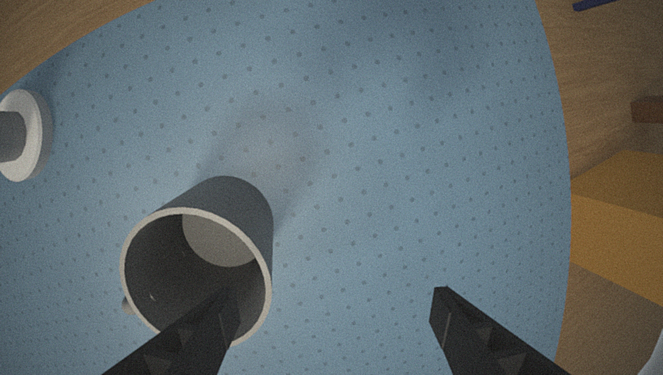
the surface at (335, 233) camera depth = 26.1 centimetres
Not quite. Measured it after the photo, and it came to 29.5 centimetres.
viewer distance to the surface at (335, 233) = 29.5 centimetres
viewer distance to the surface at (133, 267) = 15.5 centimetres
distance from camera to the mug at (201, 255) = 27.1 centimetres
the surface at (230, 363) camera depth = 30.1 centimetres
